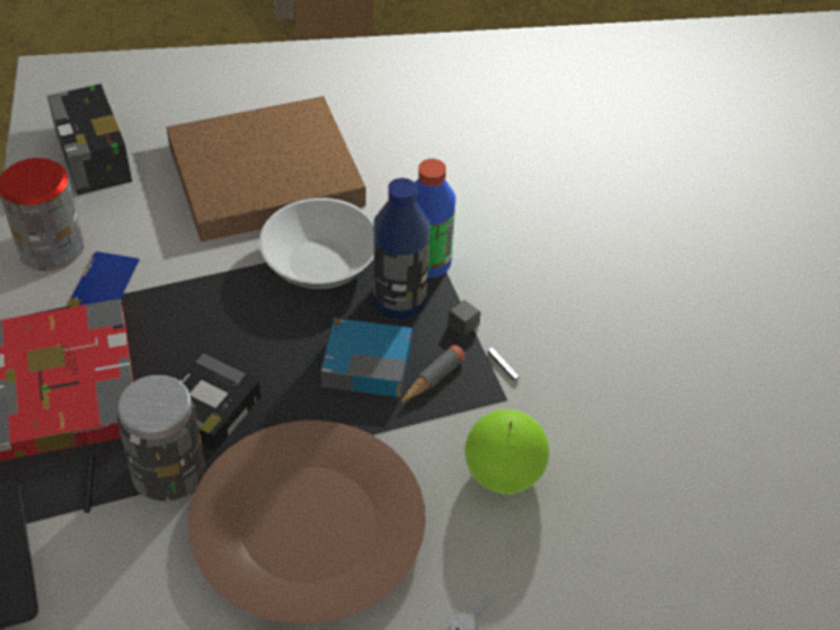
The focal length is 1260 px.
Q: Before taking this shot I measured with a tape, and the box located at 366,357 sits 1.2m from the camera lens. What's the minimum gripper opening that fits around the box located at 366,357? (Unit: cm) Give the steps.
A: Depth ≈ 120.0 cm, as given
Edge pixels: (326, 352), (408, 363)
Size in the image = √((408 - 326)² + (363 - 352)²) = 83 px
Physical size = depth · size in the image / focal length = 120.0 · 83 / 1260 = 7.9 cm
